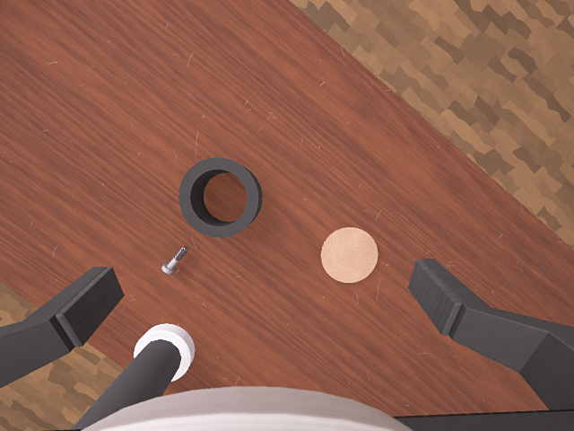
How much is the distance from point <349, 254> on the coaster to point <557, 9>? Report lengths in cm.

153.9 centimetres.

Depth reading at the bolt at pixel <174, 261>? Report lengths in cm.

34.4 centimetres.

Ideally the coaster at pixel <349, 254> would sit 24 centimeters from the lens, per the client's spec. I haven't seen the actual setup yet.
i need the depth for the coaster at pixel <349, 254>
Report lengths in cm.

35.3 centimetres.

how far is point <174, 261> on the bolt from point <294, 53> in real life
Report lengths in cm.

35.8 centimetres.

